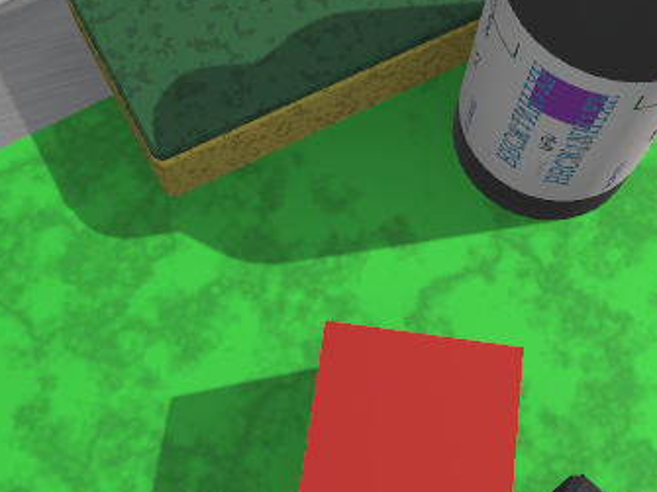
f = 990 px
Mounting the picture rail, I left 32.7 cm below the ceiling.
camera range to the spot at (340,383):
22 cm
